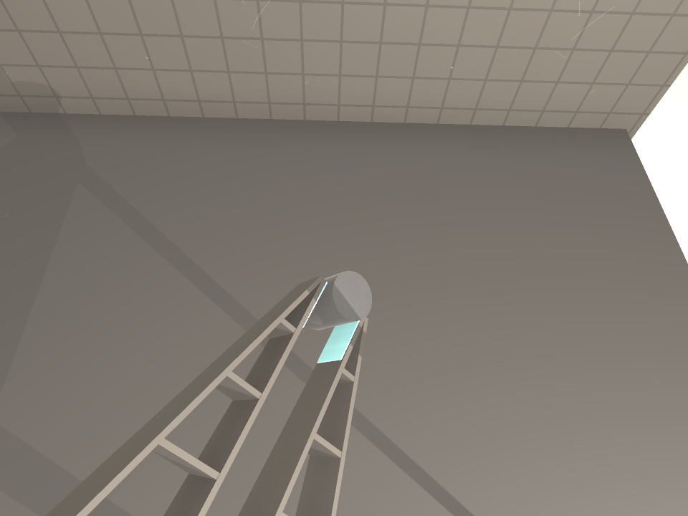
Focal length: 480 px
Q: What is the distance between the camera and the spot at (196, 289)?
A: Around 33.2 cm.
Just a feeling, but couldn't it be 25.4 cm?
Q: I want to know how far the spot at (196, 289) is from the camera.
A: Depth: 33.2 cm.
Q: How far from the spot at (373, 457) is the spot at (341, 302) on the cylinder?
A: Straight line: 13.3 cm.
